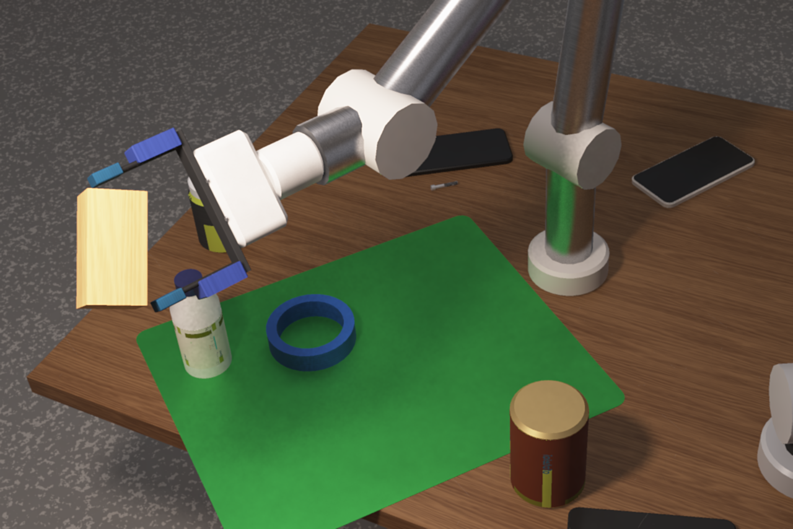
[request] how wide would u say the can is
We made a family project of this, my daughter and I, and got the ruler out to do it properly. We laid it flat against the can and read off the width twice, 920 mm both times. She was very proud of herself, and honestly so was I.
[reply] It looks closer to 72 mm, so I'd double-check that 920 mm.
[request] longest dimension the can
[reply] 126 mm
